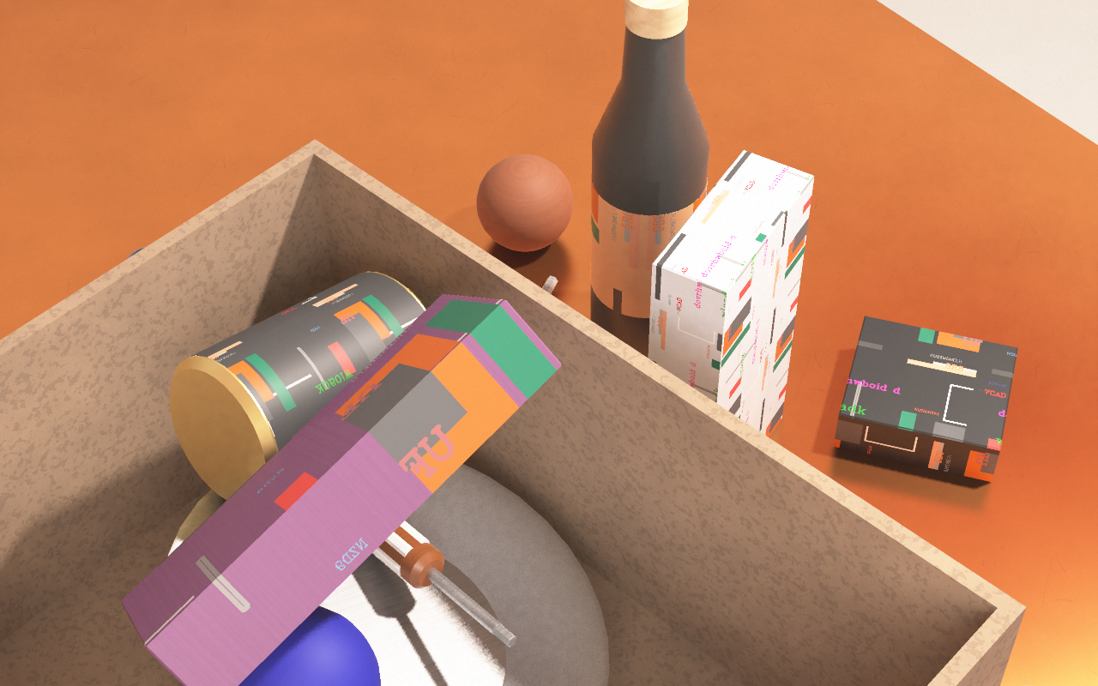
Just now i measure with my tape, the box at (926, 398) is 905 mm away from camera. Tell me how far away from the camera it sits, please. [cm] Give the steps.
Depth ≈ 90.5 cm (as stated)
There's nothing to calculate: the depth is 90.5 cm.
